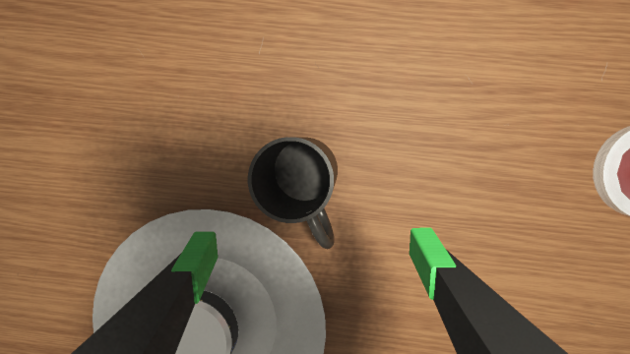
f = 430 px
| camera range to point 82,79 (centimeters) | 44.5 |
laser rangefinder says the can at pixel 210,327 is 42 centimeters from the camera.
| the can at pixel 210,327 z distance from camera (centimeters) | 42 |
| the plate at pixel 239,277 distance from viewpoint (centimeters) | 45 |
